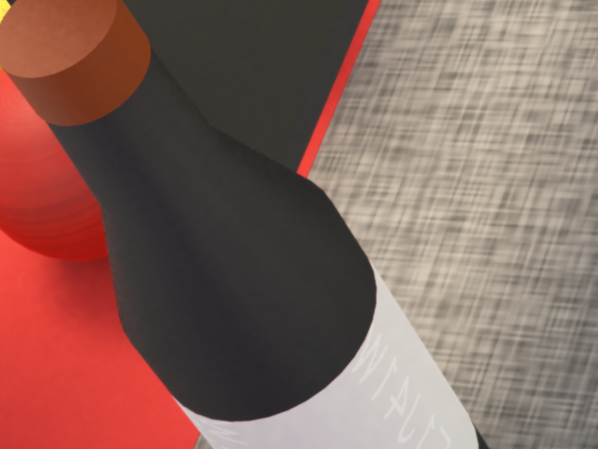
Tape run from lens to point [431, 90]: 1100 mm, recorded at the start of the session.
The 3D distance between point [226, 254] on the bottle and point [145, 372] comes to 294 mm.
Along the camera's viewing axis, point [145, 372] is 1067 mm out.
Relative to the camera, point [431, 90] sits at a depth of 1100 mm.
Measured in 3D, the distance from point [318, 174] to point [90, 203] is 105 mm.
